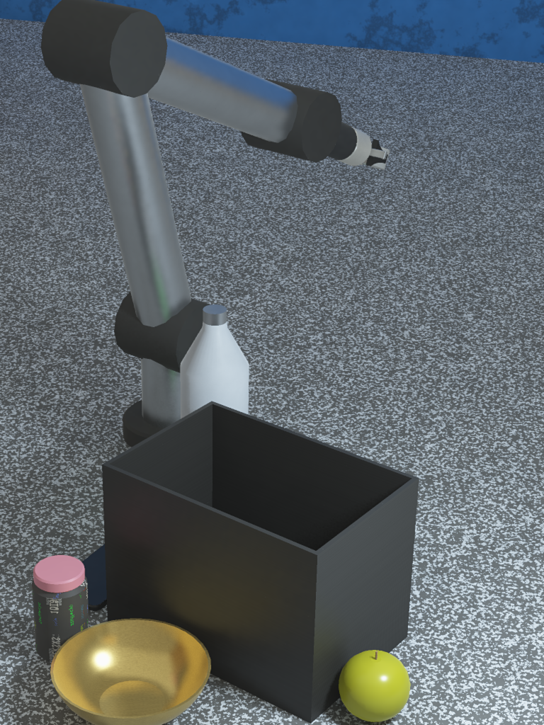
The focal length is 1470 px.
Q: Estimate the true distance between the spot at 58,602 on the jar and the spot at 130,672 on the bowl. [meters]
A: 0.12 m
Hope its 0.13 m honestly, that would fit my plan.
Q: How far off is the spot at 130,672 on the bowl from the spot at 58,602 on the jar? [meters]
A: 0.12 m
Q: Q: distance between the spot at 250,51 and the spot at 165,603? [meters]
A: 2.82 m
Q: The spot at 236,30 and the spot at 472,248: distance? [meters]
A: 1.75 m
